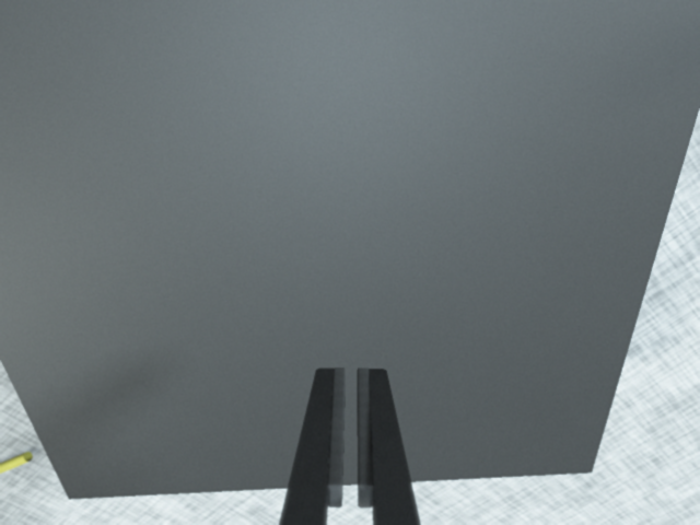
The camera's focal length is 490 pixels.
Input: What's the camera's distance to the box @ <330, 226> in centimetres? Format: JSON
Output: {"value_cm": 16.2}
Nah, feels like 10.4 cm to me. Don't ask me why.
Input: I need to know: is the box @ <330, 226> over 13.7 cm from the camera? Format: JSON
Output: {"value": true}
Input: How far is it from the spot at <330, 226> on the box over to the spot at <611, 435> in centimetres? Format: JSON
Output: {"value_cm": 23.9}
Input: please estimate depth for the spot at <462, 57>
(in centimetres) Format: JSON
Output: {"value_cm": 13.8}
